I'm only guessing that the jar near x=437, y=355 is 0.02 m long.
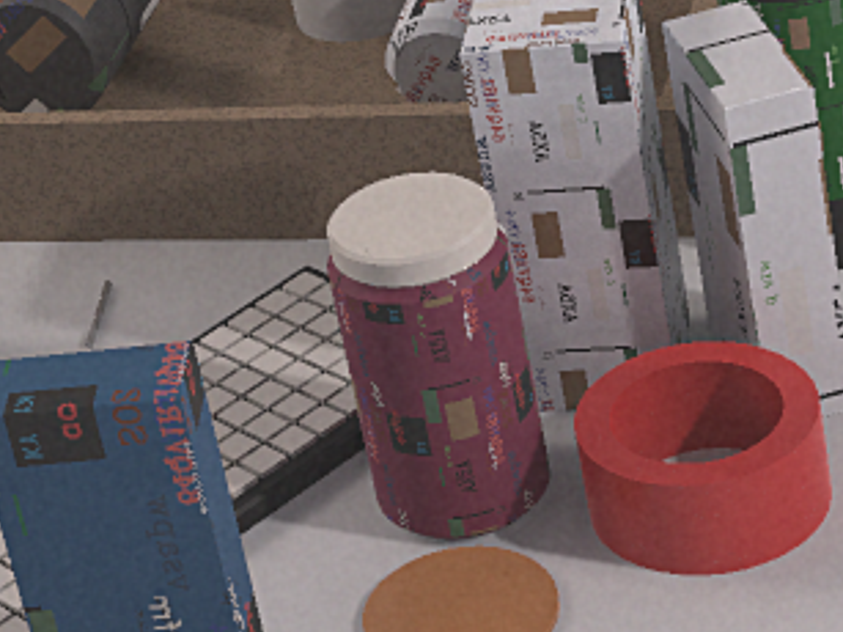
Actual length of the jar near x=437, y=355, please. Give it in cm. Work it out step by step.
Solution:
Distance ≈ 140.1 cm
Edges: (401, 178), (473, 536)
Size in the image = sqrt((473 - 401)^2 + (536 - 178)^2) = 365 px
Focal length ≈ 3160 px
Actual size = distance * size in the image / focal length = 140.1 * 365 / 3160 = 16.2 cm
